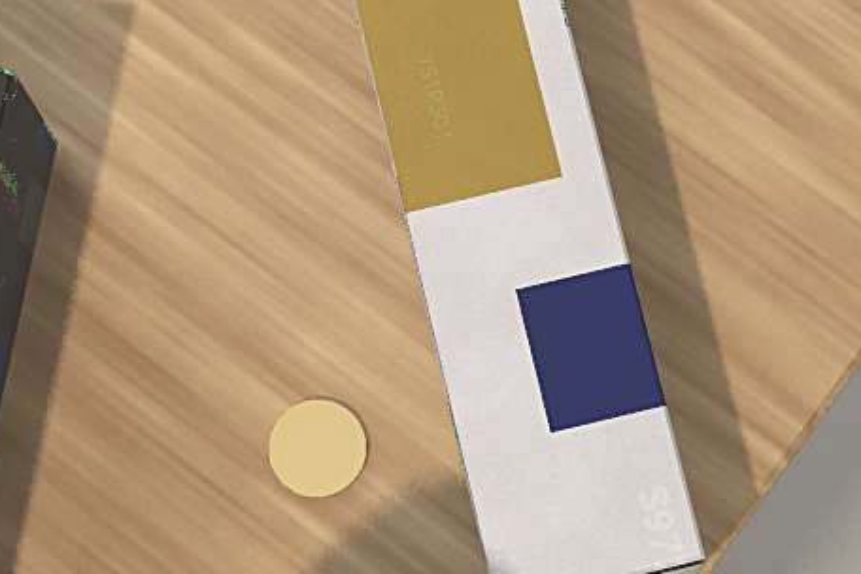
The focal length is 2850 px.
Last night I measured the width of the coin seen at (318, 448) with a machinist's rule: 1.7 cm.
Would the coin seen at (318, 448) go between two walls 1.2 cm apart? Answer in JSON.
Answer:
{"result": false}
